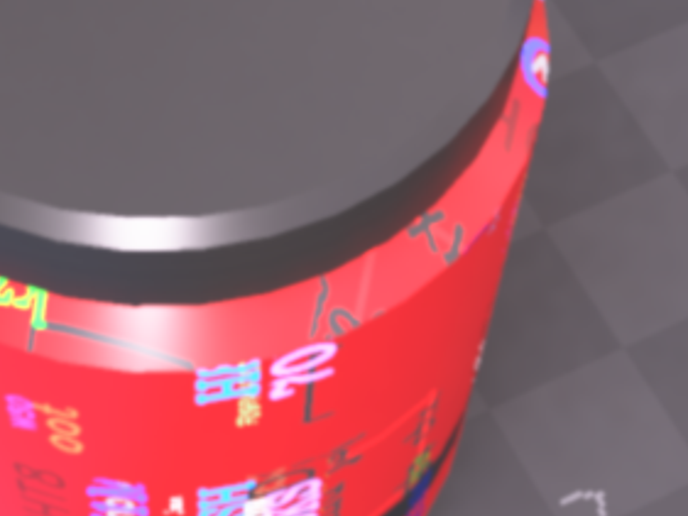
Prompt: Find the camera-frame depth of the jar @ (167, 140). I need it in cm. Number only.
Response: 18.6

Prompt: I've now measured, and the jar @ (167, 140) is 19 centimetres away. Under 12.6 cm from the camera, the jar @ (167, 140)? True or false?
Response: False

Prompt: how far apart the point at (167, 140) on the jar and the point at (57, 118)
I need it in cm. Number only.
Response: 1.1

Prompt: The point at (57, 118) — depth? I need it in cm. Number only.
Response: 19.1

